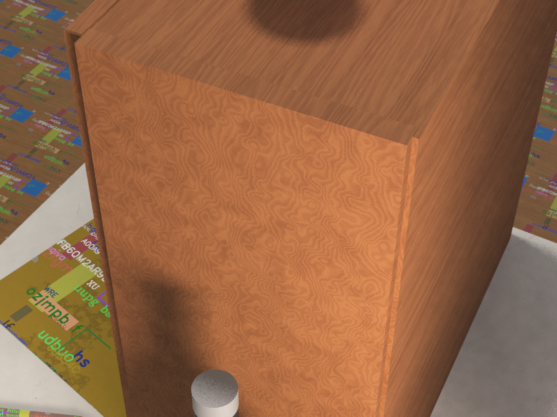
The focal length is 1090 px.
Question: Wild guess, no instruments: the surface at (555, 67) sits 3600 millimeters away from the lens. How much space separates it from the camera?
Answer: It's 2946 millimeters away.

